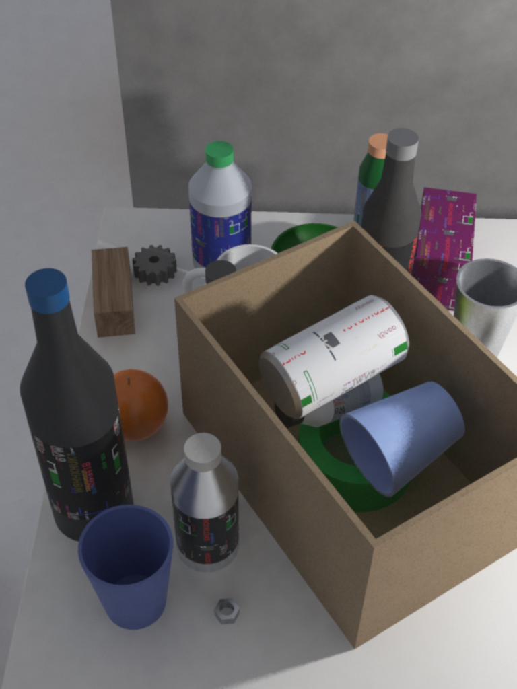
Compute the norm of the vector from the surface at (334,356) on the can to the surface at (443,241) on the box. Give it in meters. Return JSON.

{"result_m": 0.302}

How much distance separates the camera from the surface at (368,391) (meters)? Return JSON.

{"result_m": 0.916}

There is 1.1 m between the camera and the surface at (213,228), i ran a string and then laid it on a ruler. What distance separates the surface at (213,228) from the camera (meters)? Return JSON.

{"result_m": 1.1}

